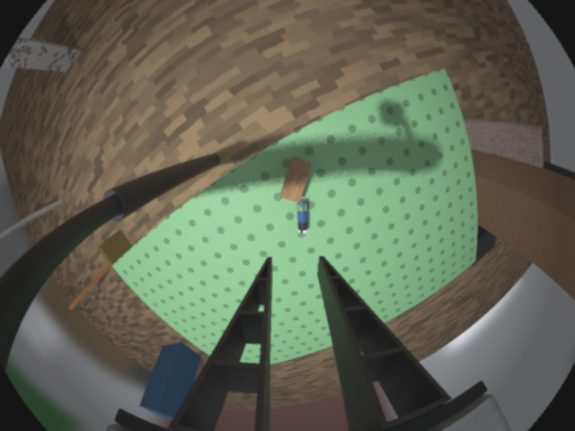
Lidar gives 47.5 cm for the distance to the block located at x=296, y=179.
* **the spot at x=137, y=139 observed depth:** 145.2 cm
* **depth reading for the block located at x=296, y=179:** 47.5 cm
